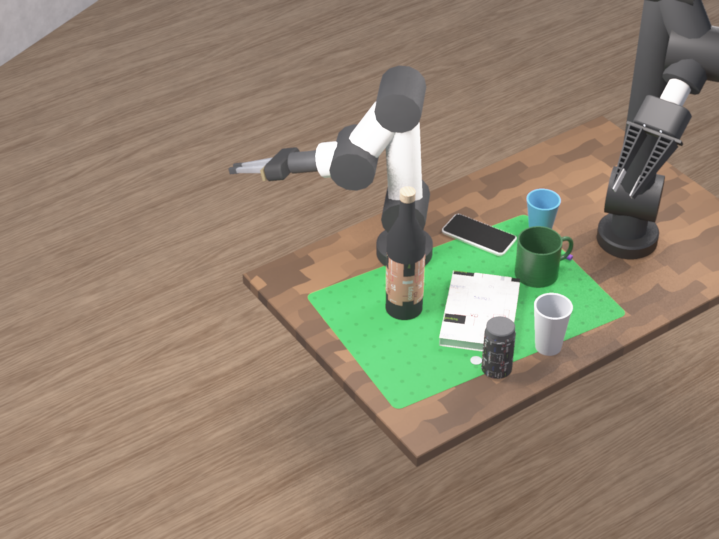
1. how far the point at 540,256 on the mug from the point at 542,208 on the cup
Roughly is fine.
roughly 0.2 m
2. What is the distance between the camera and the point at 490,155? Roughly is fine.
roughly 4.5 m
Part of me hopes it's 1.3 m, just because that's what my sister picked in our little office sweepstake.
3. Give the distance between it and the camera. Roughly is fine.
roughly 4.5 m
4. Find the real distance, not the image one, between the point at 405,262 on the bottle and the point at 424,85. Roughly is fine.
roughly 0.3 m
